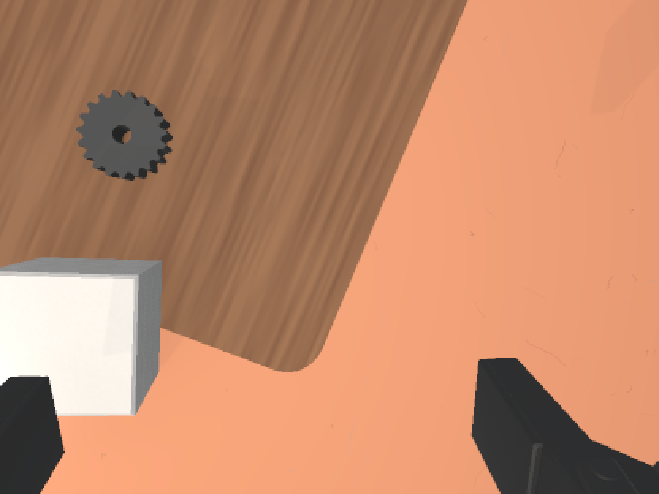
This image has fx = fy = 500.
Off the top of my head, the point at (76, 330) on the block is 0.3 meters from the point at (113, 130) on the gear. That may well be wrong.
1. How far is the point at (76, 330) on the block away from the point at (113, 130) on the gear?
roughly 0.07 meters
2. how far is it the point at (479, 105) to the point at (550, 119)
Around 0.03 meters.
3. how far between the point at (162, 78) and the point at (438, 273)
My estimate is 0.13 meters.
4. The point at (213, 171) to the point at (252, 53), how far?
Estimated: 0.05 meters.
